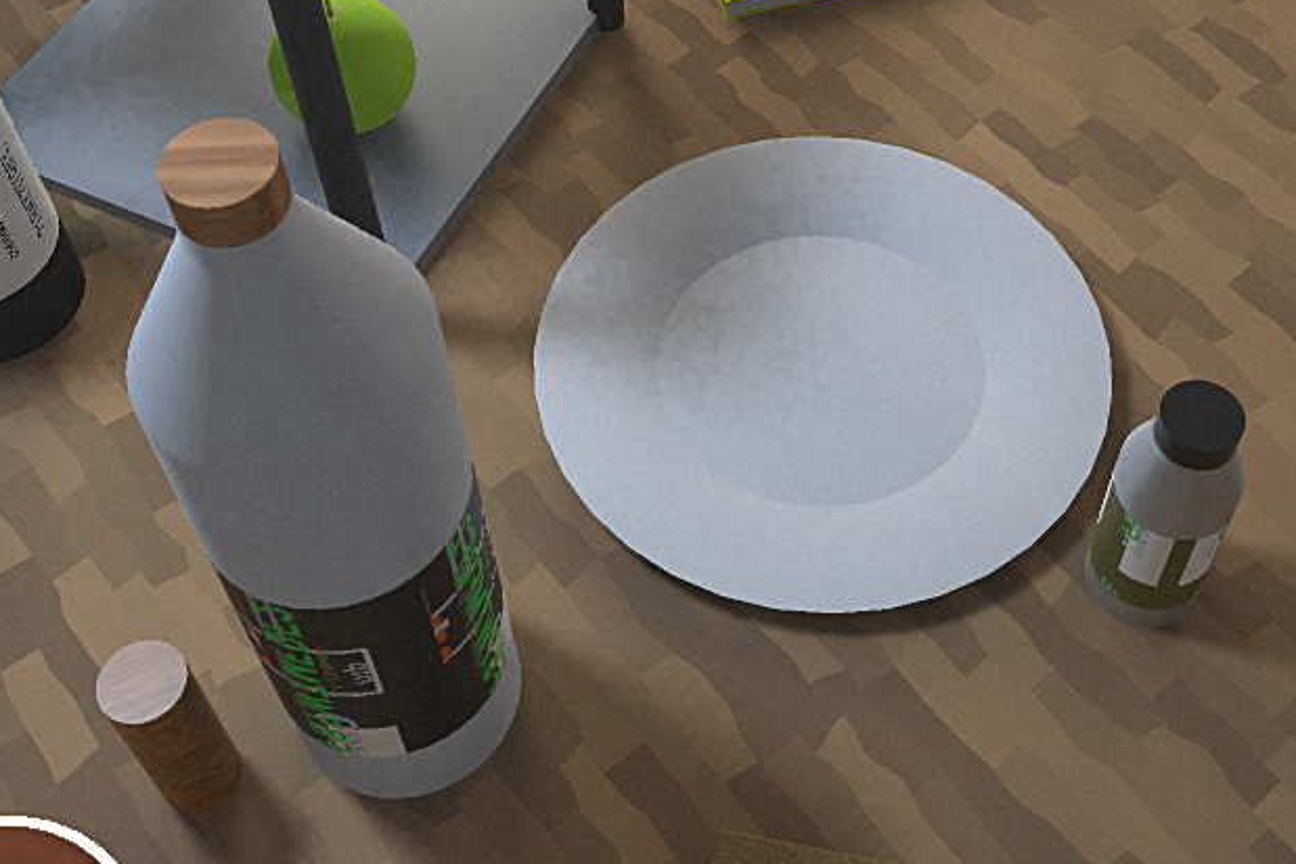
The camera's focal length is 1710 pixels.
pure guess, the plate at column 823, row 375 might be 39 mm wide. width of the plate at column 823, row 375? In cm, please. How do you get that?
Depth ≈ 74.3 cm
Opposite edges: (534, 374), (1110, 374)
Apparent span = 1110 - 534 = 576 px
Real span = depth × apparent span / focal length = 74.3 × 576 / 1710 = 25.0 cm
